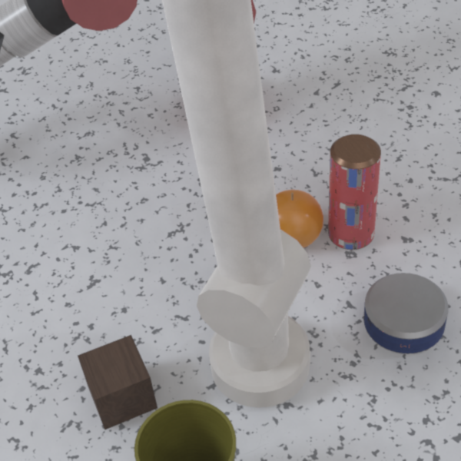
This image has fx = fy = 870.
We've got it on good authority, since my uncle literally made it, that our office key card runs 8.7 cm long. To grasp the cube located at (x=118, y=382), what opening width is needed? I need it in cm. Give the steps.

Distance from the camera ~ 82.0 cm
Endpoints: (91, 392), (146, 371)
Apparent span = sqrt((146 - 91)**2 + (392 - 371)**2) = 59 px
Actual span = distance from the camera * apparent span / focal length = 82.0 * 59 / 870 = 5.6 cm
